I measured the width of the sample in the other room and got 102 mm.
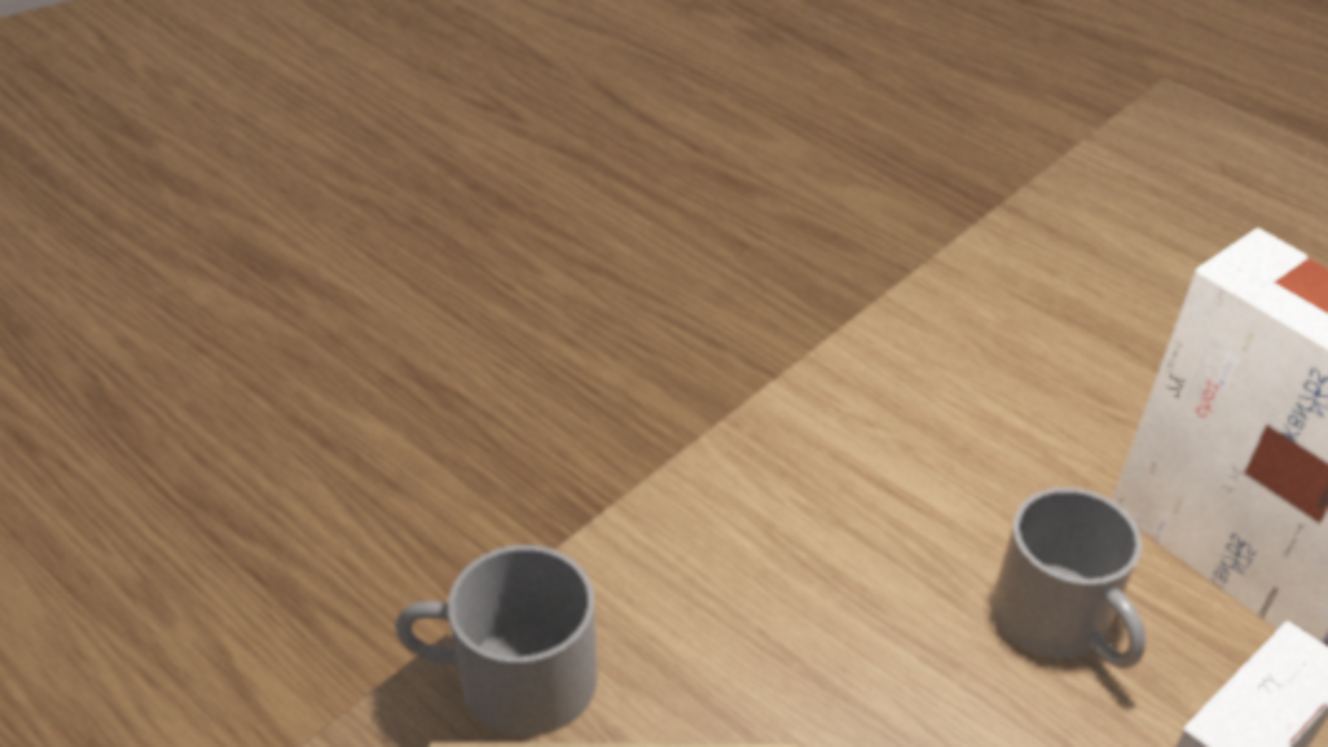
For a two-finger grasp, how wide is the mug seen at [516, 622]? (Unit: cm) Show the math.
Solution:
Distance from the camera: about 85.2 cm
Endpoints: (460, 576), (590, 702)
Span in pixels = sqrt((590 - 460)^2 + (702 - 576)^2) = 181 px
Focal length: about 1410 px
True span = distance from the camera * span in pixels / focal length = 85.2 * 181 / 1410 = 10.9 cm
